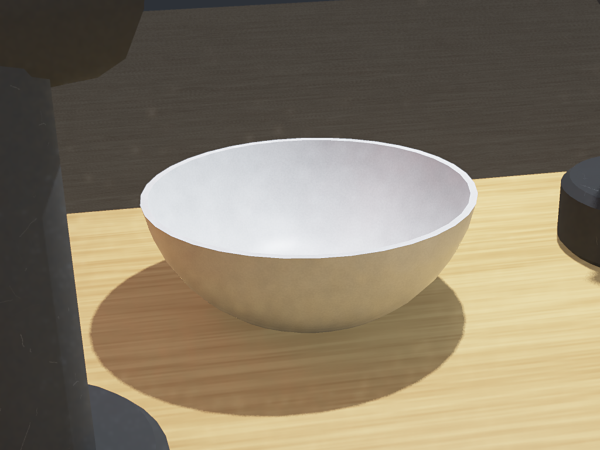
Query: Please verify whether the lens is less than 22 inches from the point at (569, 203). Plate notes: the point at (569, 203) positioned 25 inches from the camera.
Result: No.
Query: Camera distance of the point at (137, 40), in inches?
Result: 202.9 inches.
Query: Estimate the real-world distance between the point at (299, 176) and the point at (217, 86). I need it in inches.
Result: 143 inches.
